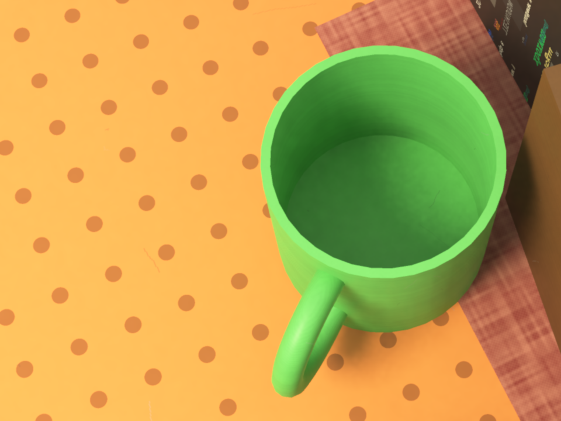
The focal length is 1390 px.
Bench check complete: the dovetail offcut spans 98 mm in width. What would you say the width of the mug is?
68 mm wide.

